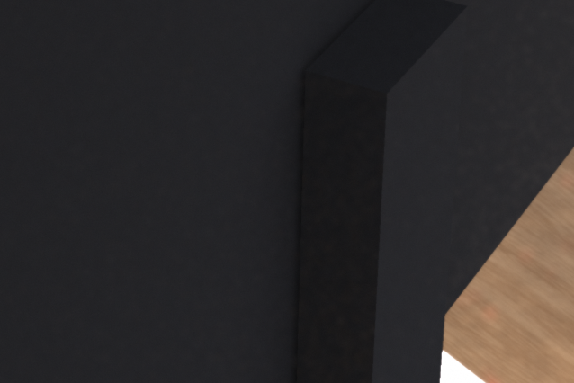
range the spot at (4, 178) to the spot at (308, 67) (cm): 15.6
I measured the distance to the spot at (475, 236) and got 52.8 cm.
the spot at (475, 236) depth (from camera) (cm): 52.8
